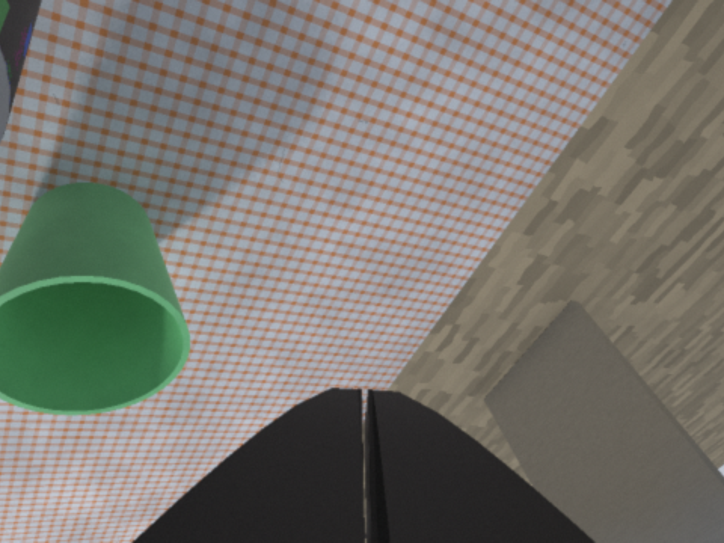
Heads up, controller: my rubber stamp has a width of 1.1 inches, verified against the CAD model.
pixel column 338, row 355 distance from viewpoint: 16.2 inches
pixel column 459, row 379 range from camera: 84.3 inches
